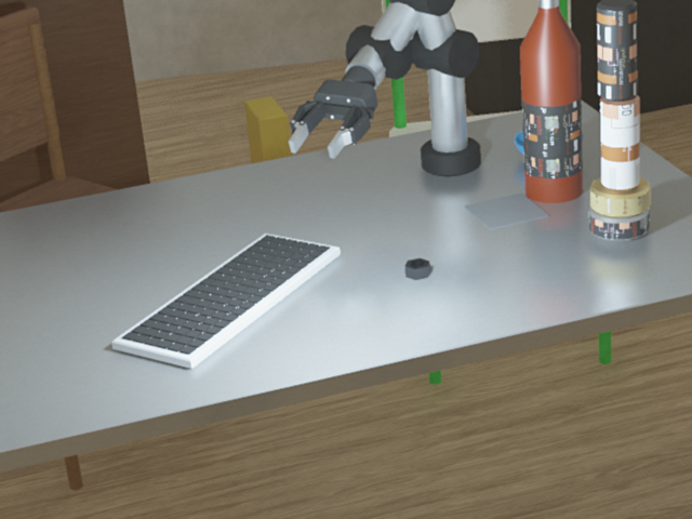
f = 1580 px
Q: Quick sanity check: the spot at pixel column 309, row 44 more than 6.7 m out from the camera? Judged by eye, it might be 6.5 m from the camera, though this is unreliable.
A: No
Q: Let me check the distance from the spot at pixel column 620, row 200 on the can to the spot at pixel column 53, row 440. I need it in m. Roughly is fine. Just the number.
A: 0.9
